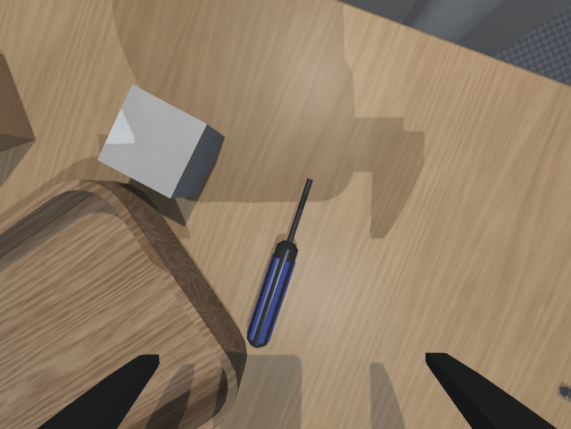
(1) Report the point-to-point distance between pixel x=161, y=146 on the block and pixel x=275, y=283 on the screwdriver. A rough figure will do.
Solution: 10 cm.
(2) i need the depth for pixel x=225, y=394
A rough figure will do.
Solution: 19 cm.
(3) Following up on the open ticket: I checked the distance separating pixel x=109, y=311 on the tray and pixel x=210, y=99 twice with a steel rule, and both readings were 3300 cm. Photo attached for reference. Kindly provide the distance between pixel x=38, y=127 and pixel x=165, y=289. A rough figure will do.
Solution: 13 cm.
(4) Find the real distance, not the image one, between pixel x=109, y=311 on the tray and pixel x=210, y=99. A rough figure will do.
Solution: About 15 cm, going by the photo. Is 3300 cm a typo?
